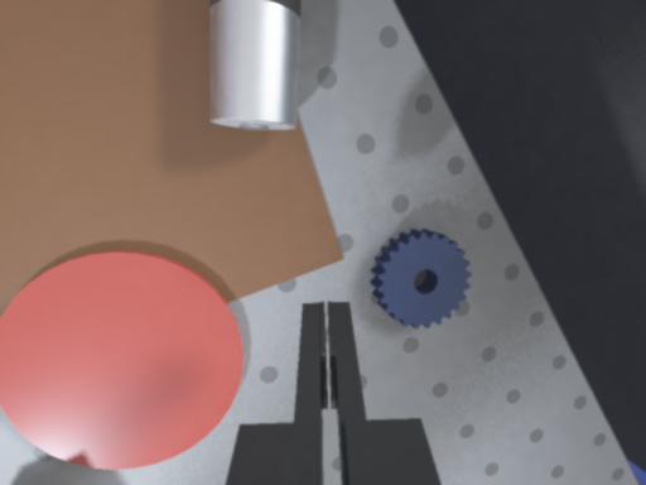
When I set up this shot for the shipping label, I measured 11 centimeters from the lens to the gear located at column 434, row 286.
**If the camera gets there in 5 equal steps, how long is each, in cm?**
2.2 centimeters

